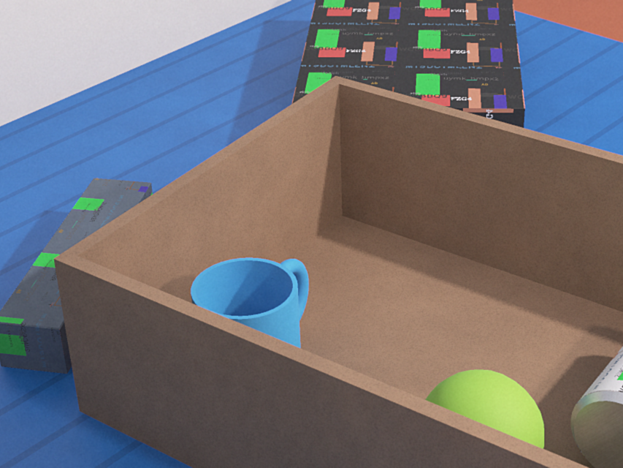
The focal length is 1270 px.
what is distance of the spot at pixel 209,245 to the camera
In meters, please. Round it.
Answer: 0.88m.
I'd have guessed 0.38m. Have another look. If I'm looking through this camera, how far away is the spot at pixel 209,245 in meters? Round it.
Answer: 0.88m.
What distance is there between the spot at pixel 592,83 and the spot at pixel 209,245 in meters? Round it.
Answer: 0.5m.
